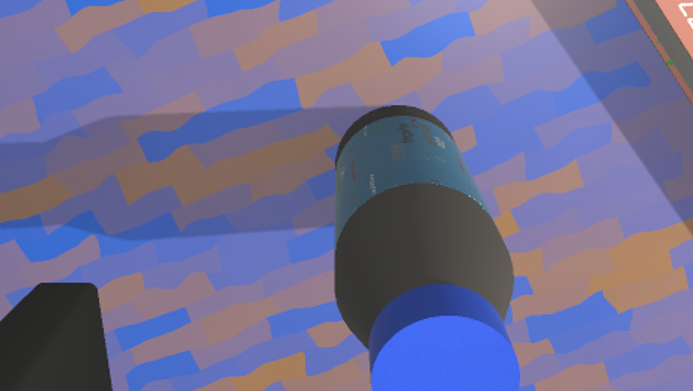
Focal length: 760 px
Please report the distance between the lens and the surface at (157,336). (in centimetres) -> It's 30.4 cm away.
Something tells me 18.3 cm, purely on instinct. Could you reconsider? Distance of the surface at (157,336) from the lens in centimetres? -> Close to 30.4 cm.
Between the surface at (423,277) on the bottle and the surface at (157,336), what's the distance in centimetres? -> The distance is about 17 cm.
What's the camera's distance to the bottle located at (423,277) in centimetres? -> That's 16.6 cm.
